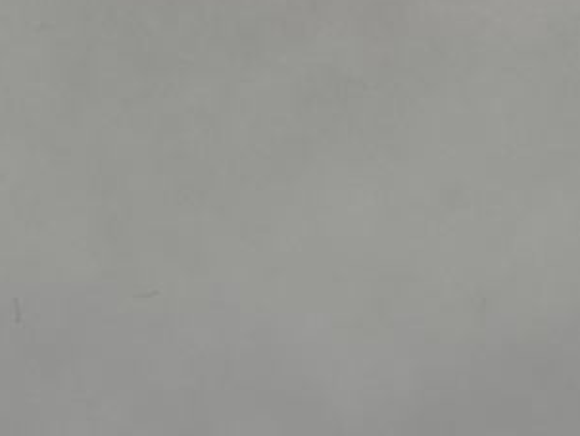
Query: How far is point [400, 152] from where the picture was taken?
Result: 20.6 cm
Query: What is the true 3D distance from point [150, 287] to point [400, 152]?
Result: 4.9 cm
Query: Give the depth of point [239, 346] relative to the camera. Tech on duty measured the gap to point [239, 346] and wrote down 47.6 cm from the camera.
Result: 47.6 cm
